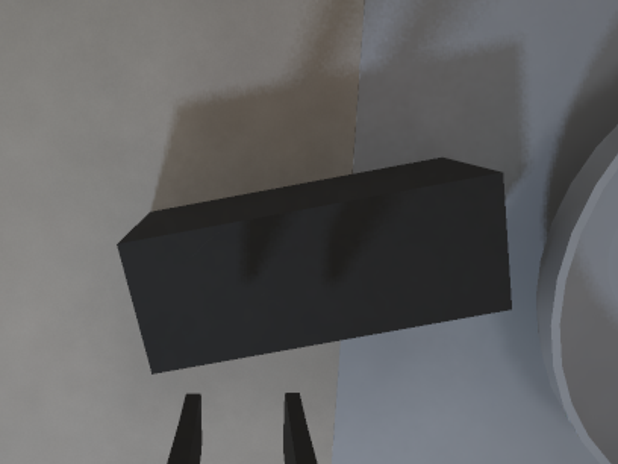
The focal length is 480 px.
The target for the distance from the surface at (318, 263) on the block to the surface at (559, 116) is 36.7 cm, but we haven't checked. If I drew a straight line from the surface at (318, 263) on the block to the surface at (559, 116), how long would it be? 12.5 cm
